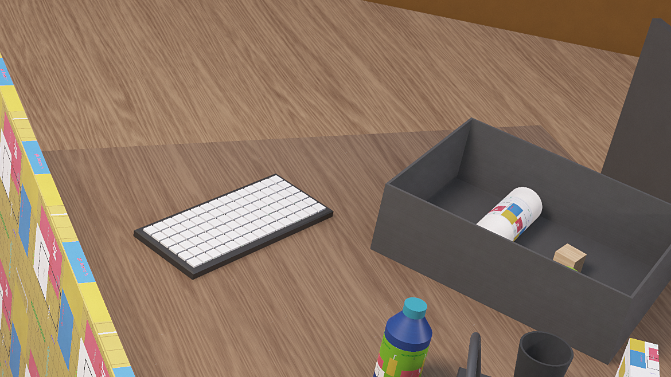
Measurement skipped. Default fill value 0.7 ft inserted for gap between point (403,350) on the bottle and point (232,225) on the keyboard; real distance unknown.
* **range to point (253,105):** 13.2 ft
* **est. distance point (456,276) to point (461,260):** 0.1 ft
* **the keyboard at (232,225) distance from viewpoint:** 6.7 ft
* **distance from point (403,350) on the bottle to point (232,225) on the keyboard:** 1.3 ft
